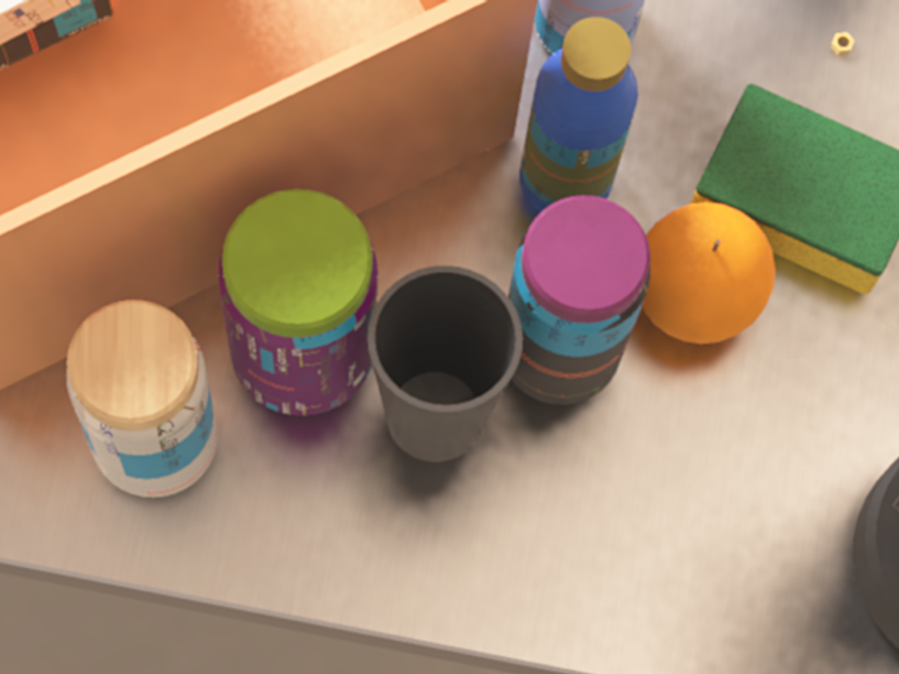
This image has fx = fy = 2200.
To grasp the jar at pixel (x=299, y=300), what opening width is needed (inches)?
3 inches
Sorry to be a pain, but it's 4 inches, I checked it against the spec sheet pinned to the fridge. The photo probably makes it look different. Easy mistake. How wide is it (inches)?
4 inches
